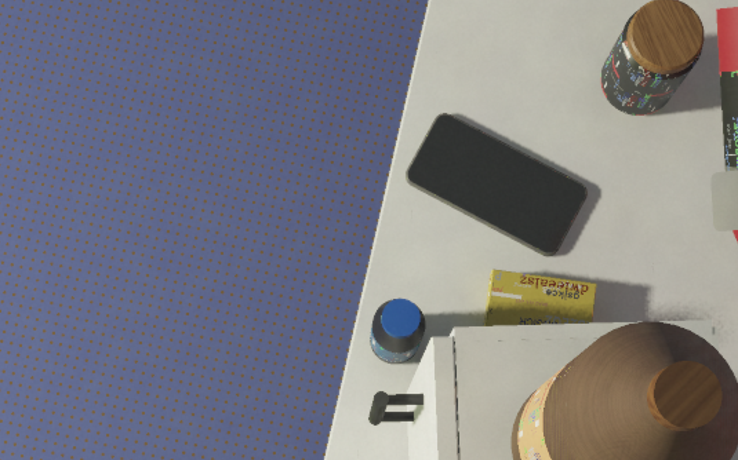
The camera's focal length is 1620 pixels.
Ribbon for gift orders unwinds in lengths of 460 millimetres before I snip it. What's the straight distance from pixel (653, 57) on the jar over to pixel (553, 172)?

Somewhere around 155 millimetres.

